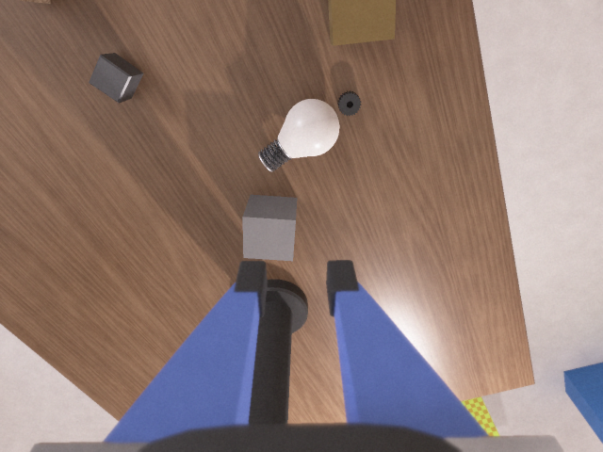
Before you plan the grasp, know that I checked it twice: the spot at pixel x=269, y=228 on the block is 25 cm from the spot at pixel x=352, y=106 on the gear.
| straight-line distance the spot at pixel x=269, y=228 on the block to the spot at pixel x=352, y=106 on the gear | 25 cm |
